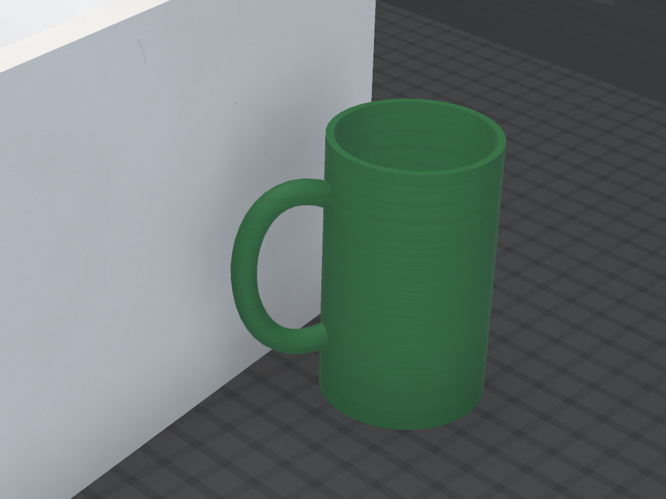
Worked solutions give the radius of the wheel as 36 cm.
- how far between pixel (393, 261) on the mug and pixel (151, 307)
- 9 cm
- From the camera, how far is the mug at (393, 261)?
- 56 cm
